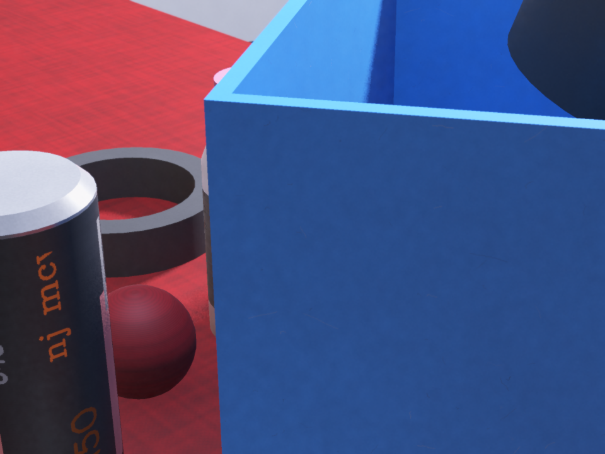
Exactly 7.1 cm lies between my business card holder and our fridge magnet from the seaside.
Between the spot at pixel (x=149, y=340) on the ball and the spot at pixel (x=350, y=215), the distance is 16.8 cm.
